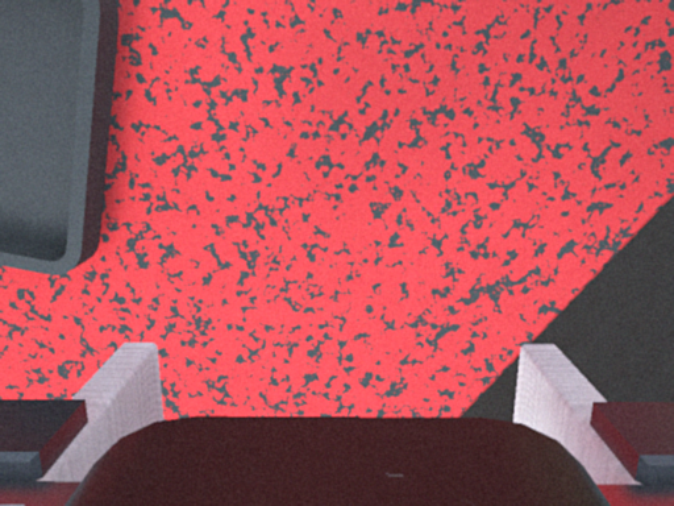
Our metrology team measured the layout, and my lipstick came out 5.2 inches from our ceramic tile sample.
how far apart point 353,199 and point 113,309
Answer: In the real scene, point 353,199 and point 113,309 are separated by 3.7 inches, point to point.
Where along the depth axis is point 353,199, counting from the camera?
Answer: The camera sees point 353,199 at a depth of 7.1 inches.
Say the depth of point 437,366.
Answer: In camera coordinates, point 437,366 has a depth of 7.7 inches.
